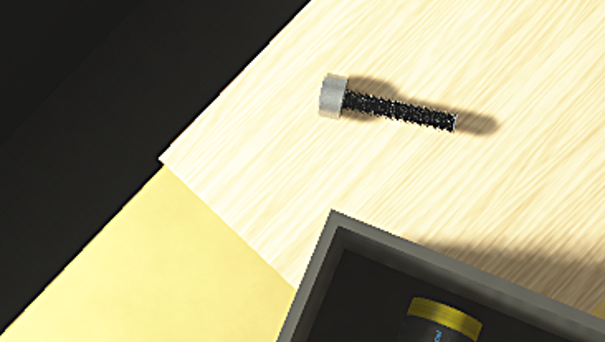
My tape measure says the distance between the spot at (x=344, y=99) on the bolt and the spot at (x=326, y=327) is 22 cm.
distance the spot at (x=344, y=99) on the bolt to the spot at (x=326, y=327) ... 22 cm.
